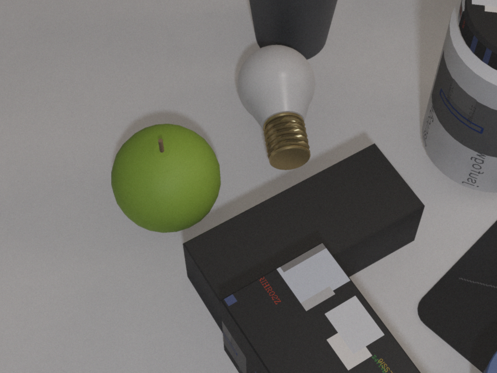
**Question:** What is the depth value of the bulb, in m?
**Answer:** 0.564 metres

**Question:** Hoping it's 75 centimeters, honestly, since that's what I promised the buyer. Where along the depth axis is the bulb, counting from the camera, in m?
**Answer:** 0.564 metres

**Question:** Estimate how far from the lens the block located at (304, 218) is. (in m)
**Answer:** 0.519 metres

